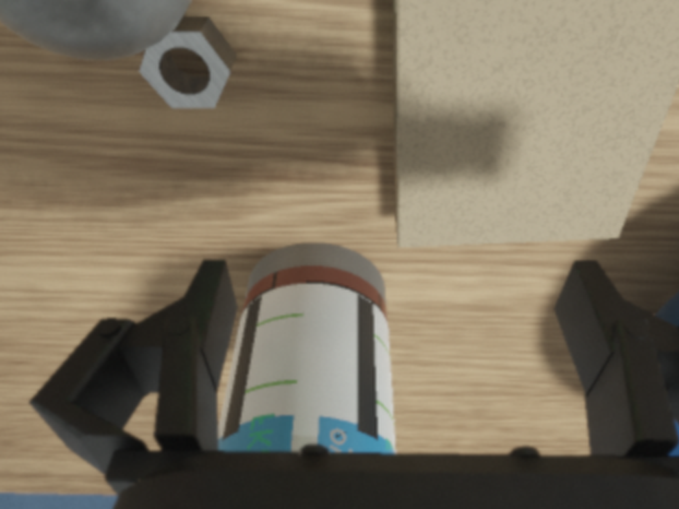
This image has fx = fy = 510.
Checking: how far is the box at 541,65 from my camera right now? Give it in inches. 6 inches
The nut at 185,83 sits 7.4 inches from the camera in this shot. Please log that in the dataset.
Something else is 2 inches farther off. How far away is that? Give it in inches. 9.4 inches
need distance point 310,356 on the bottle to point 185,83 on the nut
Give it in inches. 4.5 inches
